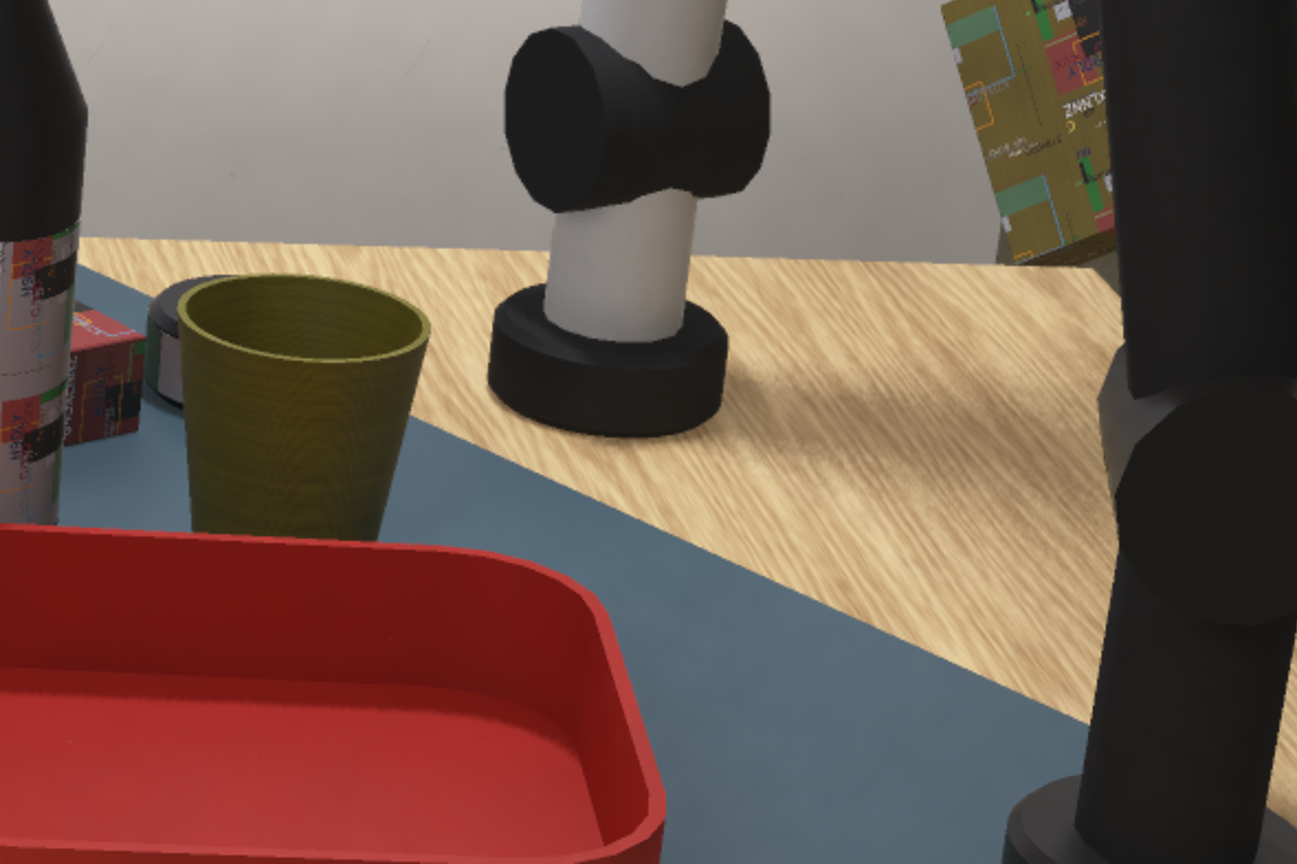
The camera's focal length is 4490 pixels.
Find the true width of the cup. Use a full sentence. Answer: Measured across, the cup comes to 0.08 m.
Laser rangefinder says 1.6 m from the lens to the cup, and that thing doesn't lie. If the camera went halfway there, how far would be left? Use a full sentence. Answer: That comes to 0.8 m.
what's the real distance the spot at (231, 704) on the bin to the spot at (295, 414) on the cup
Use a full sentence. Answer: Between the spot at (231, 704) on the bin and the spot at (295, 414) on the cup, the distance is 0.12 m.
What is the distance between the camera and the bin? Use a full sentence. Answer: The z-distance from the camera to the bin is 1.54 m.
